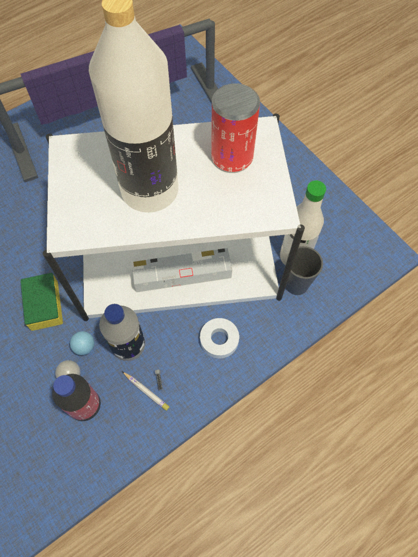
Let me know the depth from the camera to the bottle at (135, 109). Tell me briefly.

I'd say 22.8 inches.

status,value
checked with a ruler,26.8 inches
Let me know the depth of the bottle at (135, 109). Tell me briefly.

According to the information above, 26.8 inches.

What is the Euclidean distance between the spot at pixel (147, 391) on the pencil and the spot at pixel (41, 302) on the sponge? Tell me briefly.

11.8 inches

